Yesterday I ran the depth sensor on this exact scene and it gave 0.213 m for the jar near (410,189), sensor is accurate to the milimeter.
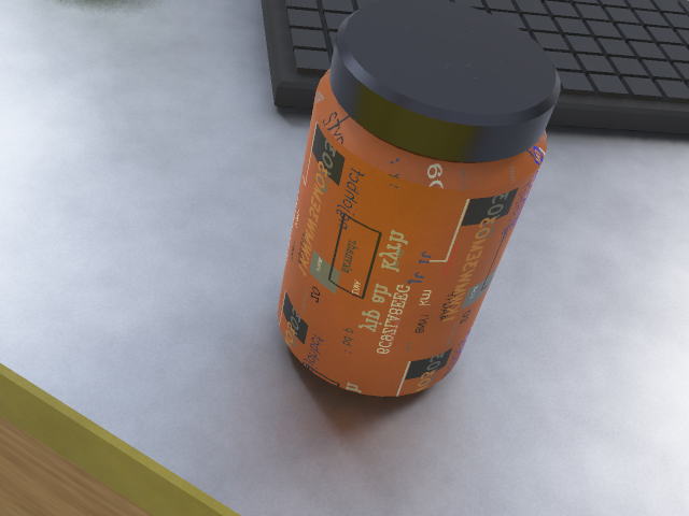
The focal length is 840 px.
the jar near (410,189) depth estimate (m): 0.213
